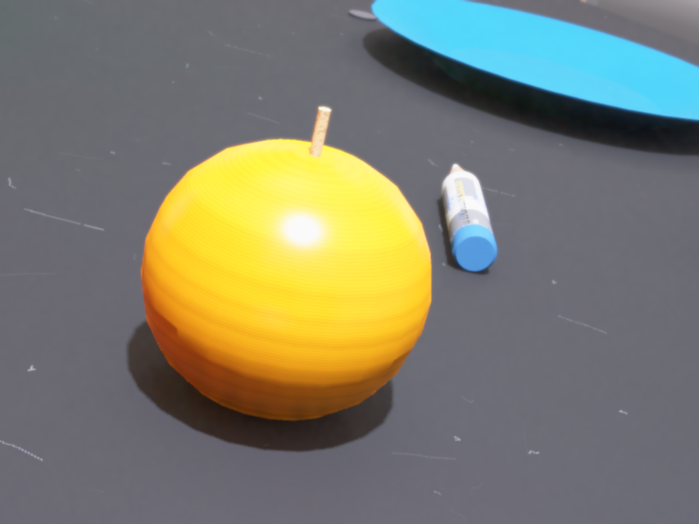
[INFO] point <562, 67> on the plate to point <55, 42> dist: 325mm
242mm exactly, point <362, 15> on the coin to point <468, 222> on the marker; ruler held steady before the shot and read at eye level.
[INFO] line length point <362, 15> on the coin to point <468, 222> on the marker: 242mm
